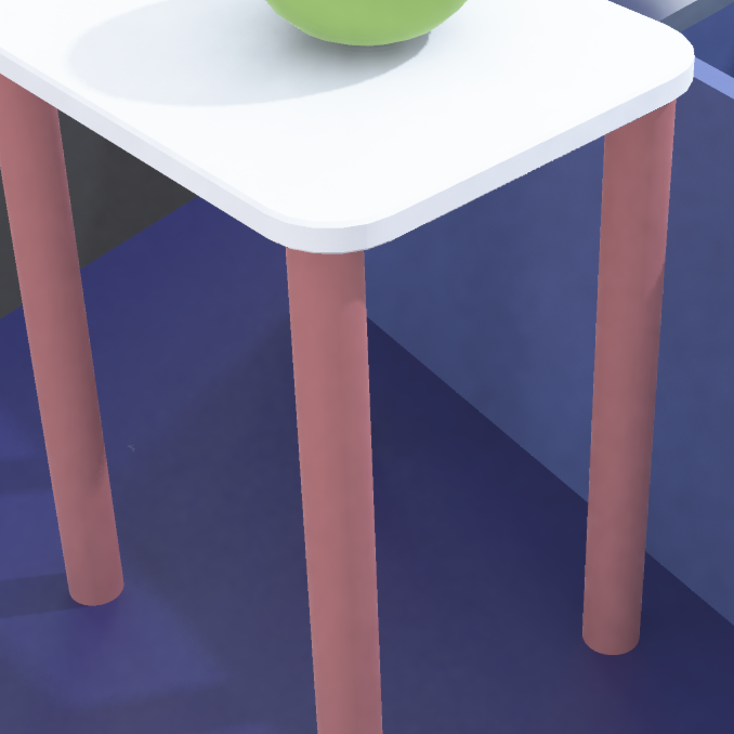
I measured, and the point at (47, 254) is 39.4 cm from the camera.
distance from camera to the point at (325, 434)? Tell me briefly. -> 33.1 cm from the camera.
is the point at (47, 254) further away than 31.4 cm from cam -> yes
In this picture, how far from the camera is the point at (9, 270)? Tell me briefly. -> Depth: 74.3 cm.
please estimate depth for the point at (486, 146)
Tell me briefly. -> Depth: 32.1 cm.
